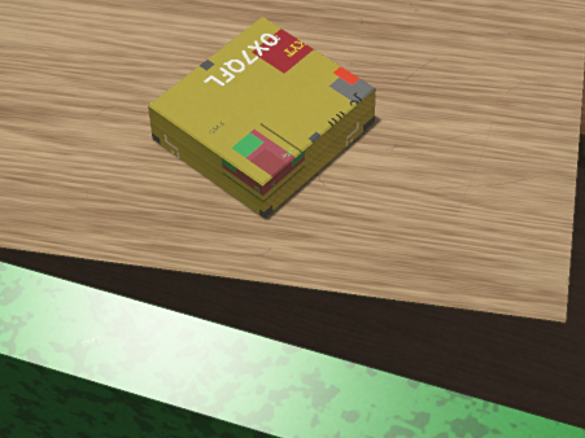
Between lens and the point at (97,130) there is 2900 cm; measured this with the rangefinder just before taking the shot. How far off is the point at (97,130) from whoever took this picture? That 2900 cm doesn't fit this picture. I'd estimate 73.6 cm.
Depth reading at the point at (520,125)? Its depth is about 73.4 cm.
